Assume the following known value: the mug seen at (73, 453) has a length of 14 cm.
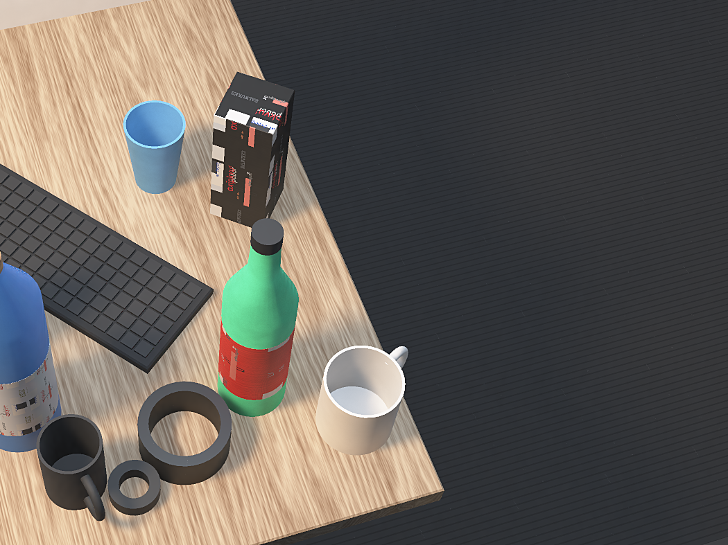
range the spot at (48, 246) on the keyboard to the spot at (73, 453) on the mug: 35.7 cm
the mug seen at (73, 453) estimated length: 14 cm
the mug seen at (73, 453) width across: 8.4 cm
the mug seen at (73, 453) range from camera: 179.2 cm
